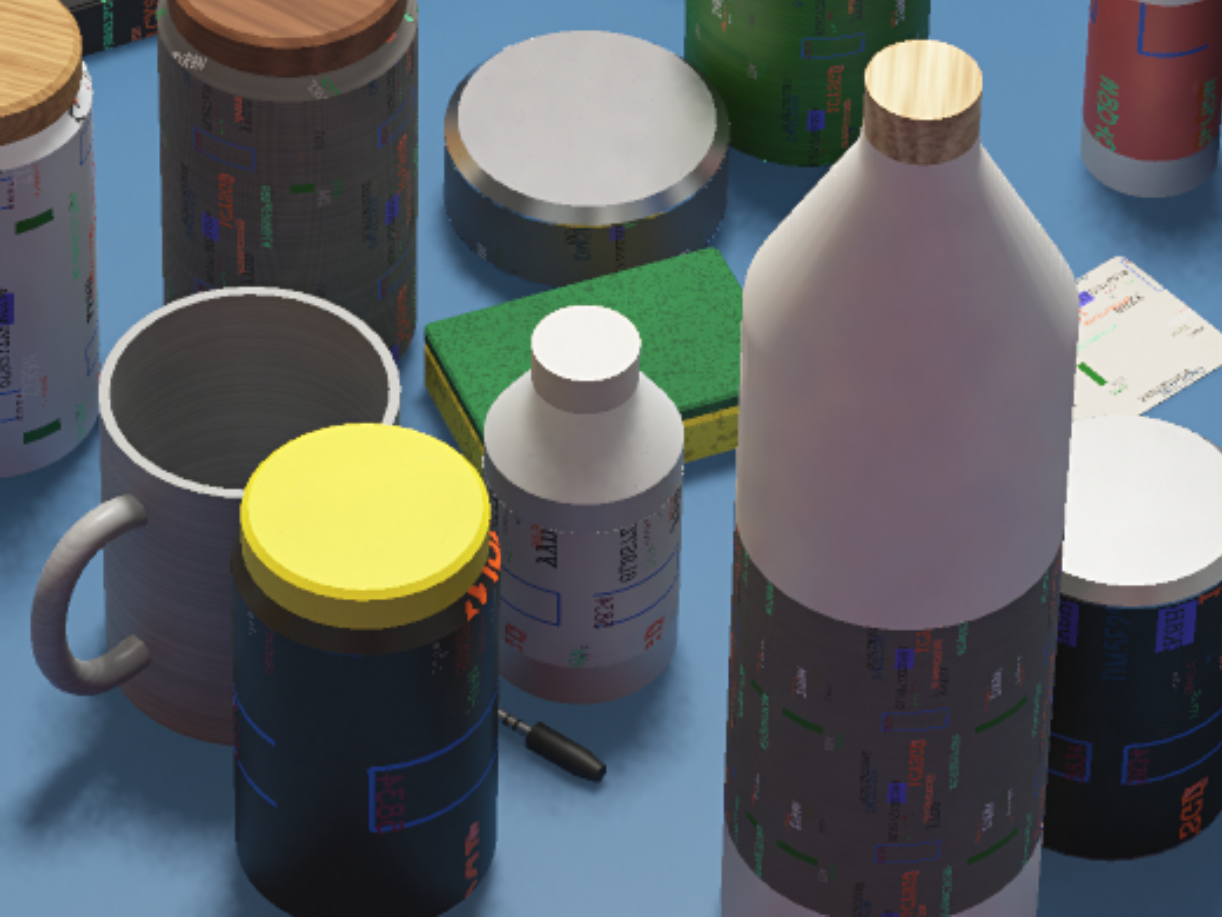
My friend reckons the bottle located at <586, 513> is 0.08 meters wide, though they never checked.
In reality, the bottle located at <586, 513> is 0.05 meters wide.
